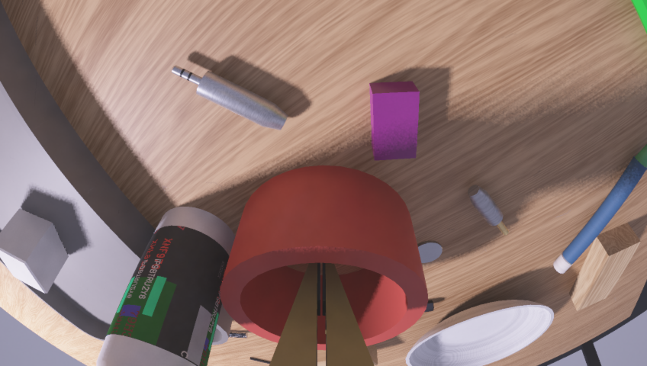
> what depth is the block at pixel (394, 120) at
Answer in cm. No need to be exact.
11 cm
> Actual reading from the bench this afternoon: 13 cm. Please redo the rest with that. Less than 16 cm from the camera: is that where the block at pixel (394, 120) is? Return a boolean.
True
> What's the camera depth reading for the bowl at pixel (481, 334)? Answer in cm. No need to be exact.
28 cm
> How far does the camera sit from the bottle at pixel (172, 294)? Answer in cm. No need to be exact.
14 cm
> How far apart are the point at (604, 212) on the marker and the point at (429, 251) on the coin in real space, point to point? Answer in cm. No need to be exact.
14 cm
